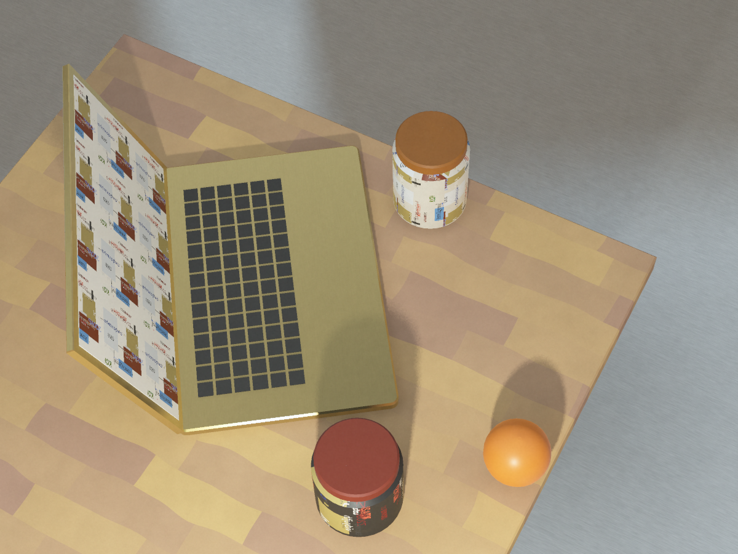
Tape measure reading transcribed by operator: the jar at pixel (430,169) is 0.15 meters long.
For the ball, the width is 0.07 meters.
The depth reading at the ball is 1.44 meters.
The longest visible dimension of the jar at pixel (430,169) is 0.15 meters.
